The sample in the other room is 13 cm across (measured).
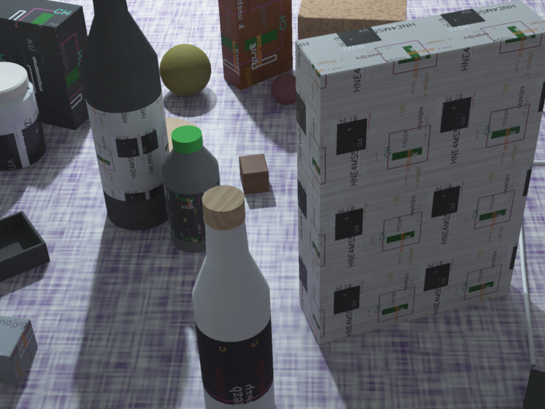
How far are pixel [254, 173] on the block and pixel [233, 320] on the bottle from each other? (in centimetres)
roughly 34 cm
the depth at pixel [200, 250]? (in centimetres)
roughly 94 cm
